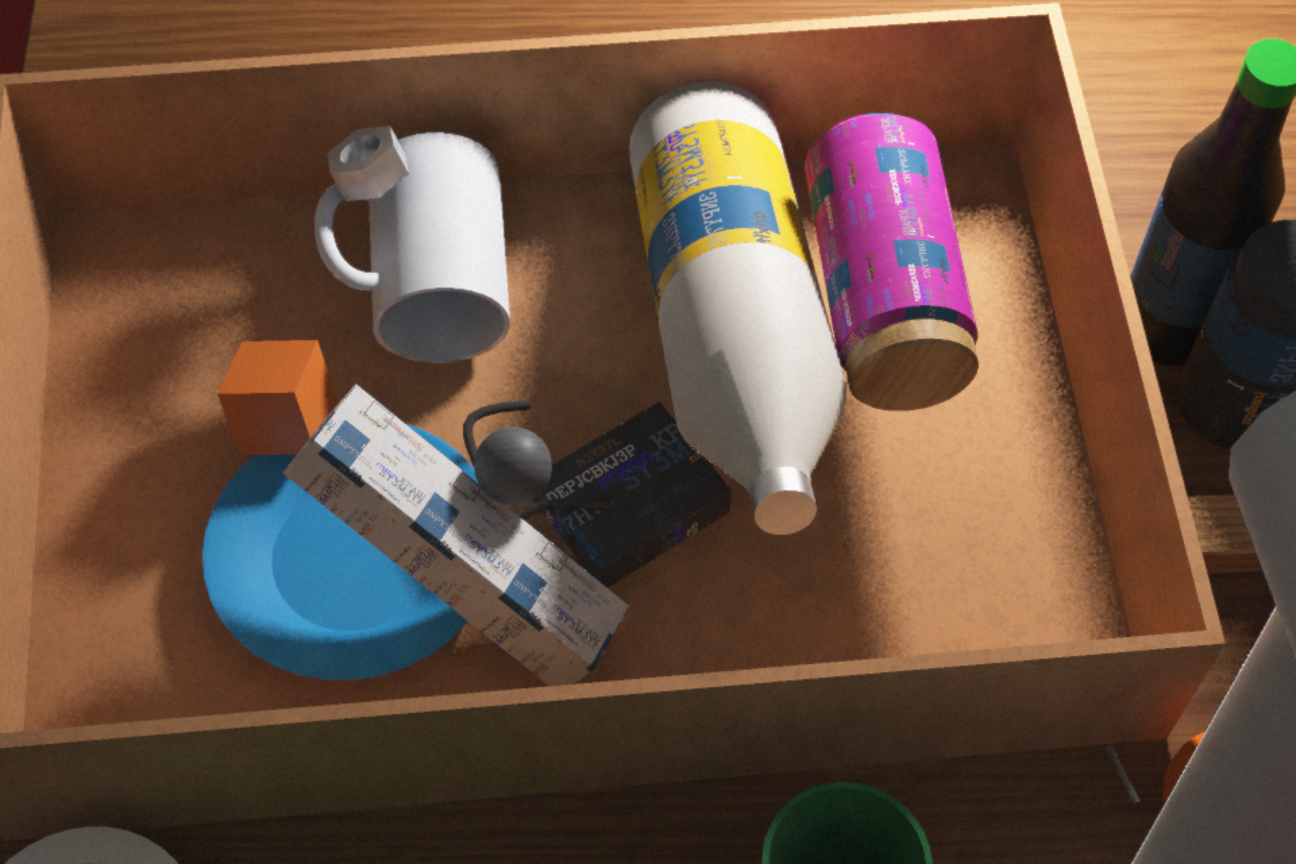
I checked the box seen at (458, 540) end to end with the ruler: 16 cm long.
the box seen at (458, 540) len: 16 cm
